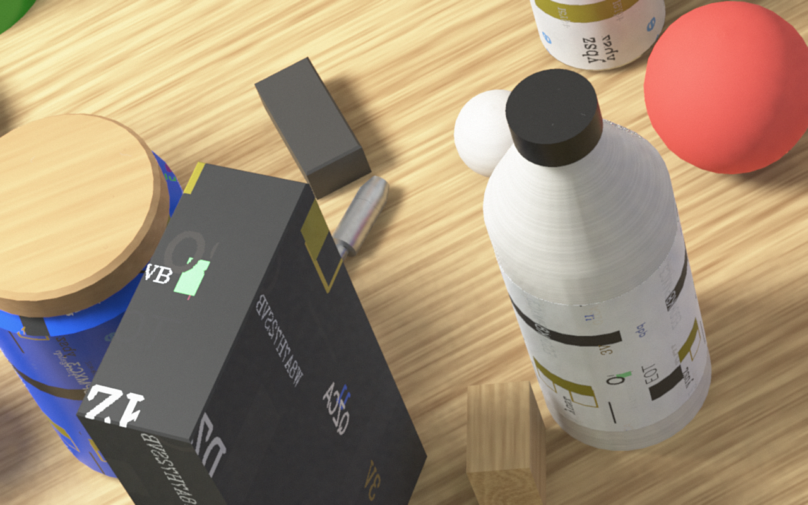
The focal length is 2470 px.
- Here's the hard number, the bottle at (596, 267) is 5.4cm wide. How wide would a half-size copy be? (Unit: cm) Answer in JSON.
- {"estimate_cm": 2.7}
